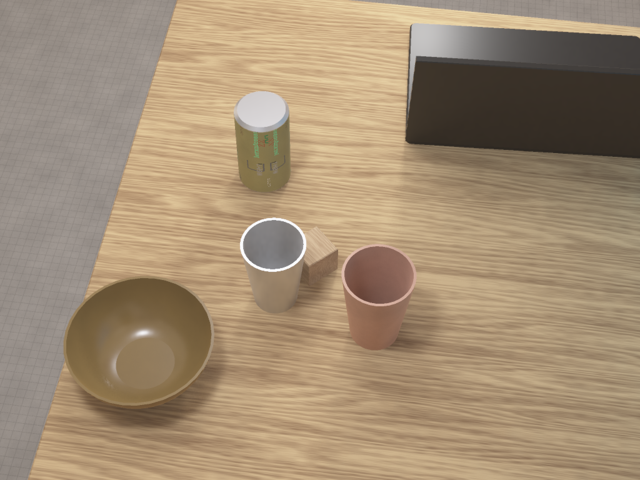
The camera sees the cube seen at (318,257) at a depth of 49 inches.
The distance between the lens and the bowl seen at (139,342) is 48.1 inches.
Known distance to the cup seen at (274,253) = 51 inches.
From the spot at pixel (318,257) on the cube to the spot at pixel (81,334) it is 11.6 inches.
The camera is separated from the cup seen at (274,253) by 51 inches.
